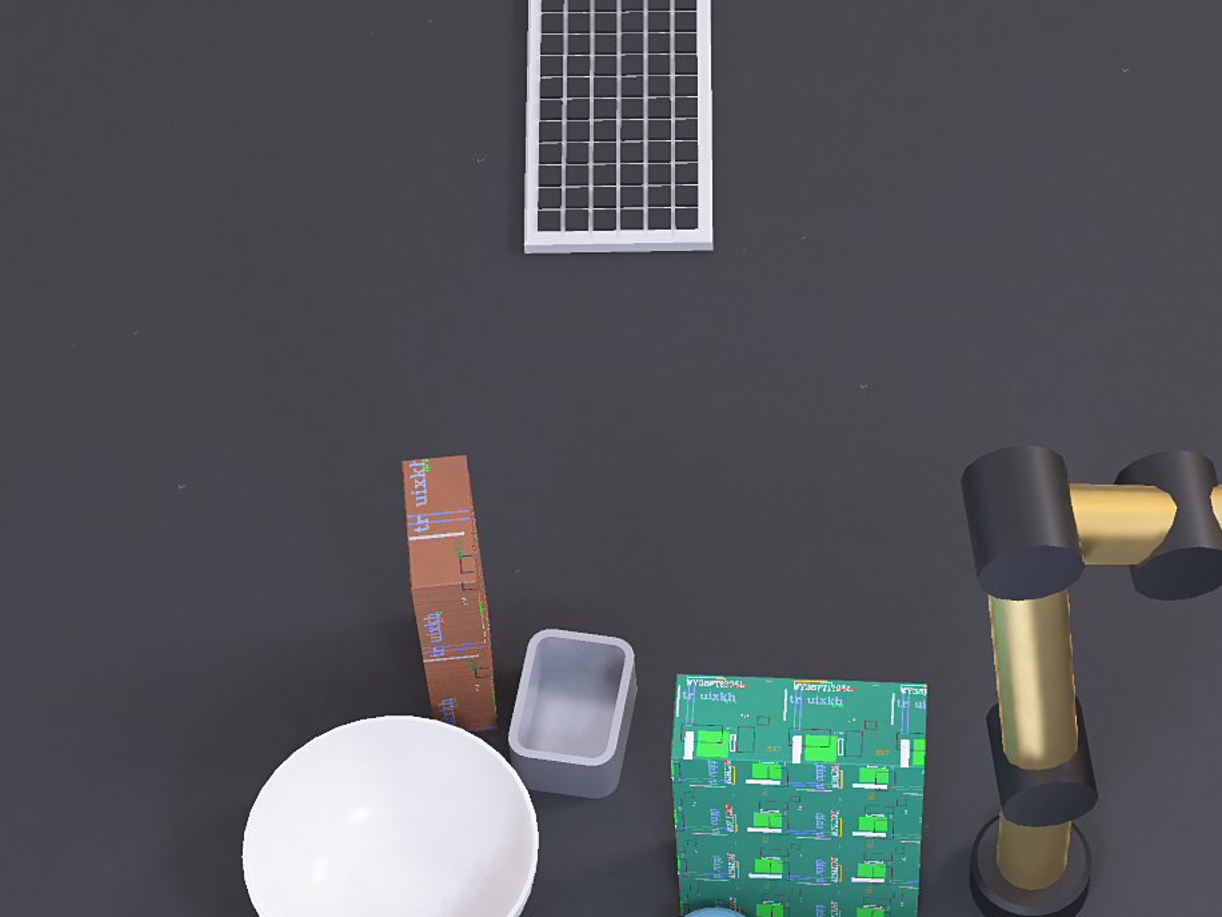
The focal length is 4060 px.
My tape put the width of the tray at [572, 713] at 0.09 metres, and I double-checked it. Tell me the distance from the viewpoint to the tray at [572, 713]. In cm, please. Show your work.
True size = 9.0 cm (as stated)
Edge pixels: (516, 702), (629, 724)
Size in the image = sqrt((629 - 516)^2 + (724 - 702)^2) = 115 px
Distance = focal length * true size / size in the image = 4060 * 9.0 / 115 = 317.7 cm
